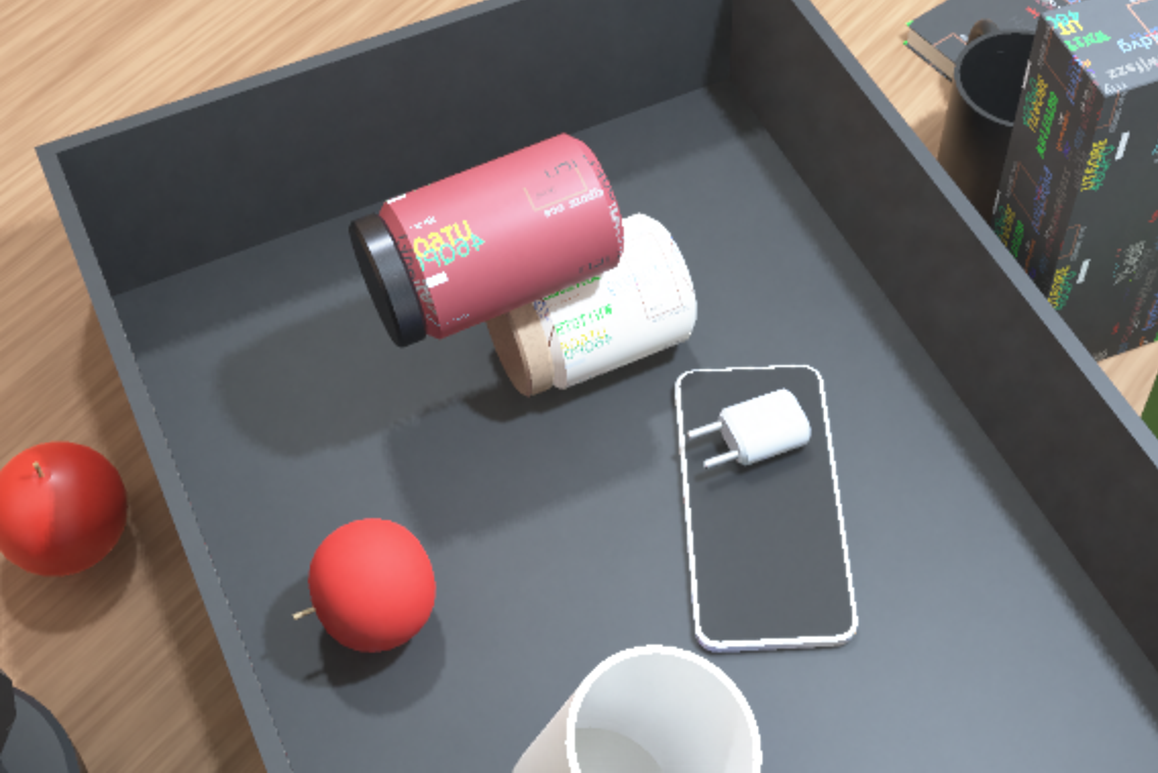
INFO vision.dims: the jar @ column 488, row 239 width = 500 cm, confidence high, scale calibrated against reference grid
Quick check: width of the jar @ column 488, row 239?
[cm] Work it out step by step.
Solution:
500 cm can't be right, so I'll go by the picture.
Distance: about 84.6 cm
Opposite edges: (463, 172), (516, 307)
Size in pixels = sqrt((516 - 463)^2 + (307 - 172)^2) = 145 px
Focal length: about 1780 px
Real size = distance * size in pixels / focal length = 84.6 * 145 / 1780 = 6.9 cm
